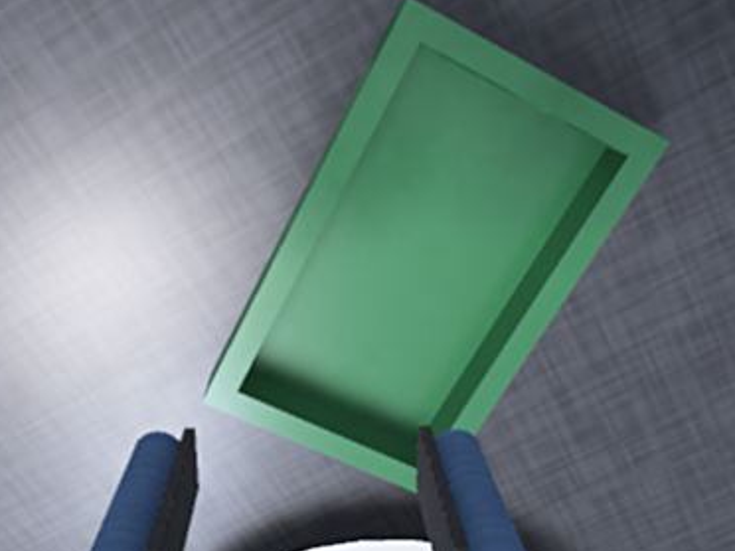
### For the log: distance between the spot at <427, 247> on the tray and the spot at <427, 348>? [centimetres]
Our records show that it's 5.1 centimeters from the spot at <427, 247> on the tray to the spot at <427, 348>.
5.1 centimeters

